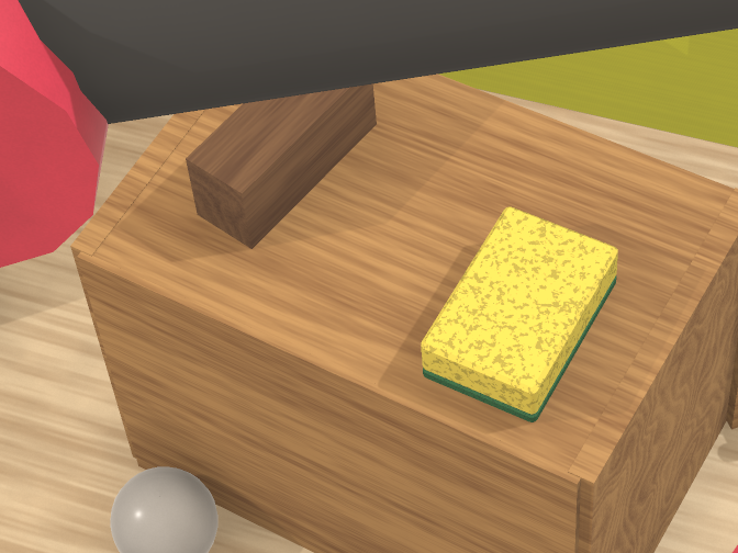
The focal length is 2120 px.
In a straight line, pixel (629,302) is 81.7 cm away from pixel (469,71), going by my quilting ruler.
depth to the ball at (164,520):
132.8 cm
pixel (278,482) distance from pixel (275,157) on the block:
23.5 cm
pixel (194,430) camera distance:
133.3 cm
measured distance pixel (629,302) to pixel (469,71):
81.7 cm
